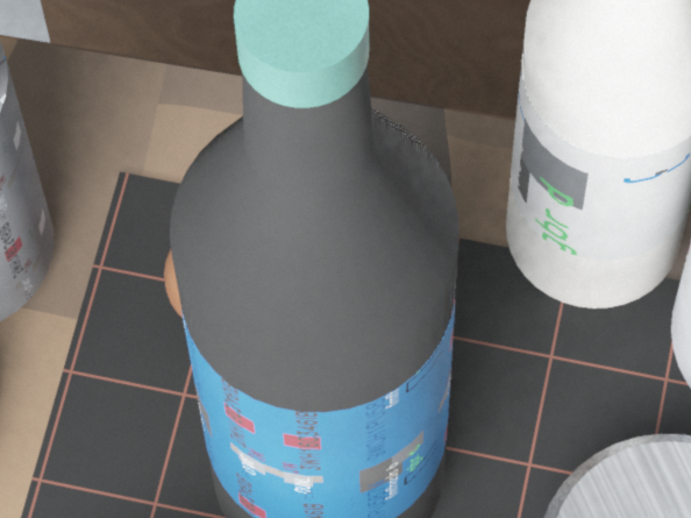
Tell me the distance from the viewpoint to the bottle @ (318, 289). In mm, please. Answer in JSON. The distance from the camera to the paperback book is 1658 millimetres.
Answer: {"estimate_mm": 647}
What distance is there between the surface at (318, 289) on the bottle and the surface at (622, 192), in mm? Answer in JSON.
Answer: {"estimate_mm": 171}
